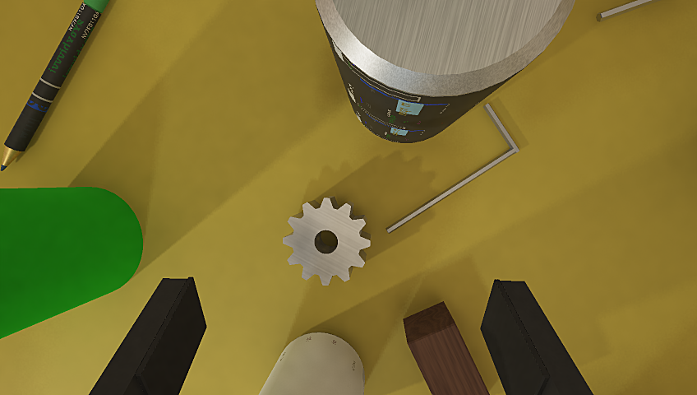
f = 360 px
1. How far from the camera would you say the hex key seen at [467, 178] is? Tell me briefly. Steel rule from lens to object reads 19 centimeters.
19 centimeters.
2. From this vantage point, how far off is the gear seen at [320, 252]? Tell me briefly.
The depth is 18.1 centimeters.
